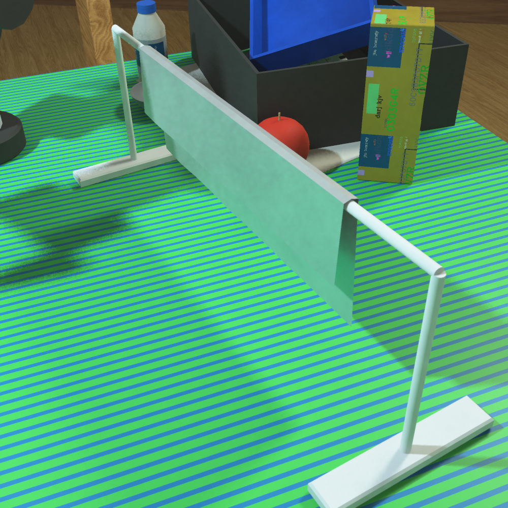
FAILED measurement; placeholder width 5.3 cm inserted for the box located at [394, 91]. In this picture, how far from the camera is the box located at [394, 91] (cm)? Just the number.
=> 76.9
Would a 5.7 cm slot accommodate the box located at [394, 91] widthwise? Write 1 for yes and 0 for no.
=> 0
